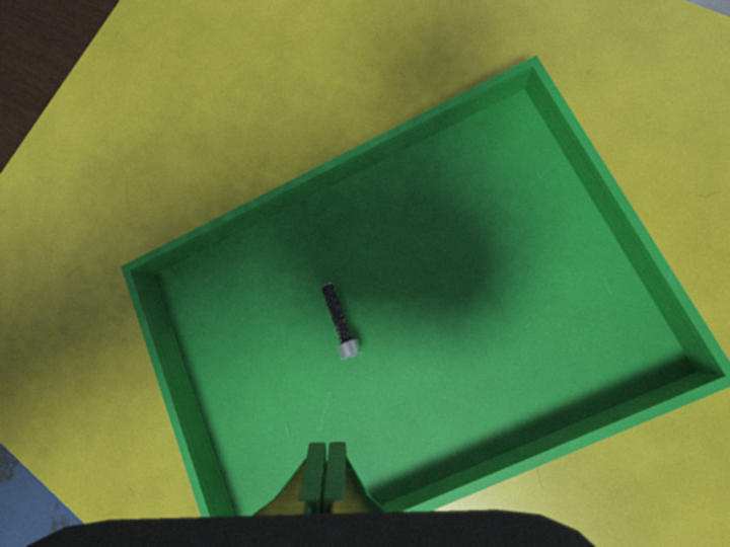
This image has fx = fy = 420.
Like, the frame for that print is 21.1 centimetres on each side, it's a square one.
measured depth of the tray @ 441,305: 23.2 centimetres
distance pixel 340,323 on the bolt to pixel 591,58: 21.1 centimetres
